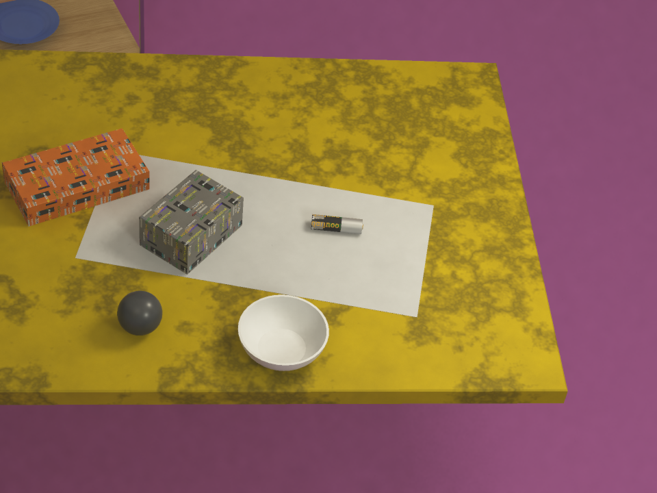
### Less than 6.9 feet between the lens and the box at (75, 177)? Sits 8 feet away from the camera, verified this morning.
no

